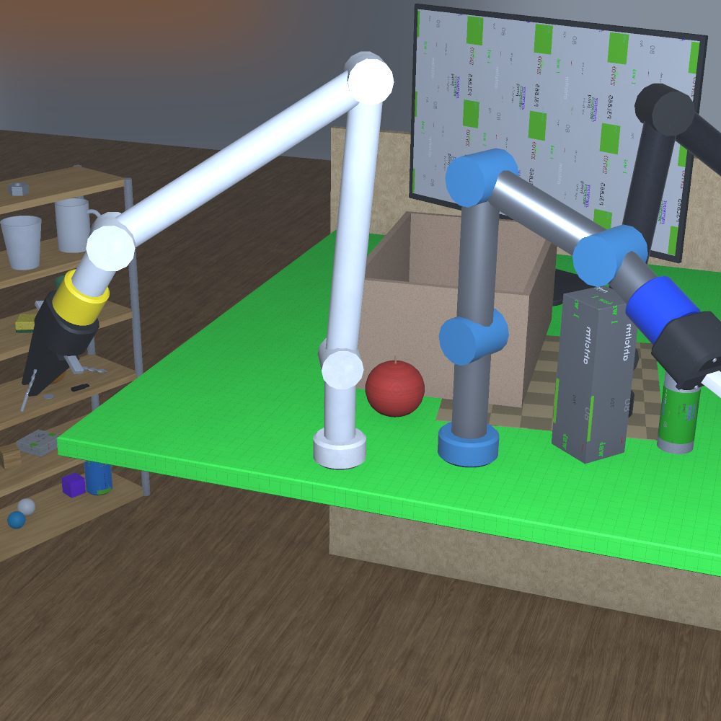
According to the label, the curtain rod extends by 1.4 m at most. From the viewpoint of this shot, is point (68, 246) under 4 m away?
yes
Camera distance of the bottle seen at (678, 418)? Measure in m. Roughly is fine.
1.6
